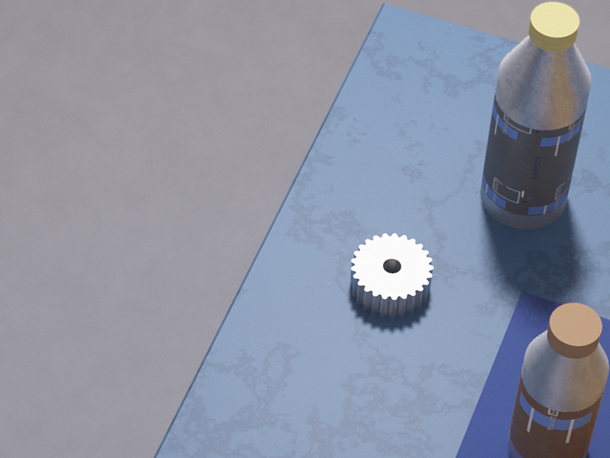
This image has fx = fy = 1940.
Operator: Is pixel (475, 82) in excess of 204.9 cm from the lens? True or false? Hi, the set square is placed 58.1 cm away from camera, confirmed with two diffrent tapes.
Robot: False
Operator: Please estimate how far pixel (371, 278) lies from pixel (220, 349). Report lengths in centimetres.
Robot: 10.9 cm
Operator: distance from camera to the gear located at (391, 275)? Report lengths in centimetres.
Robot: 126.8 cm
